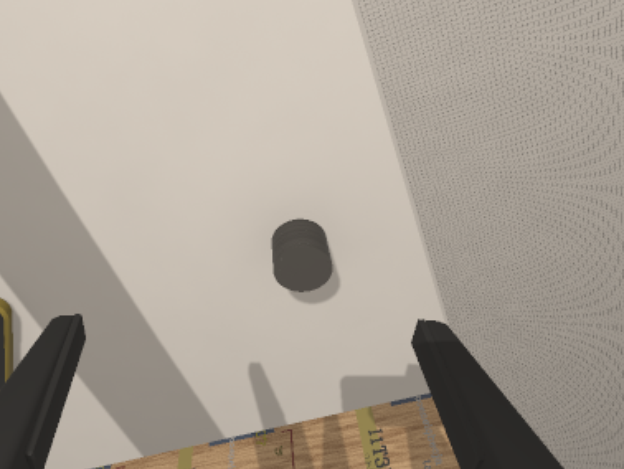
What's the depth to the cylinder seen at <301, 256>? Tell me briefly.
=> I'd say 227 millimeters.
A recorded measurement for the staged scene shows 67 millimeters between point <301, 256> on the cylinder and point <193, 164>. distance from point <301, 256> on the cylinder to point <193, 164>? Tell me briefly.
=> Based on your figure, 67 millimeters.
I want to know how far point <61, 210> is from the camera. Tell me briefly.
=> That's 234 millimeters.
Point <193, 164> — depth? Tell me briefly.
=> The depth is 226 millimeters.
